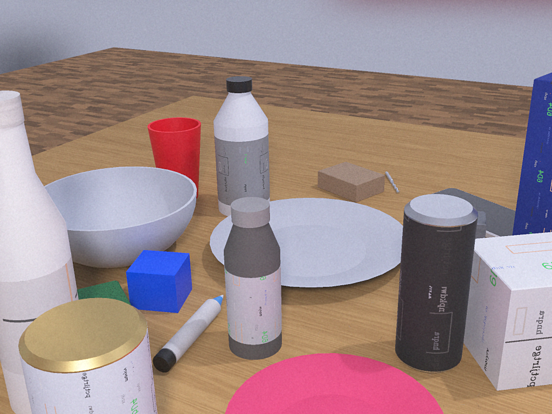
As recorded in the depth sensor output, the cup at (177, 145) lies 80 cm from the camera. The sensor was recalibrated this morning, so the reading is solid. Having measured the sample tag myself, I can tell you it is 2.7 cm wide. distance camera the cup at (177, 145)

80 cm

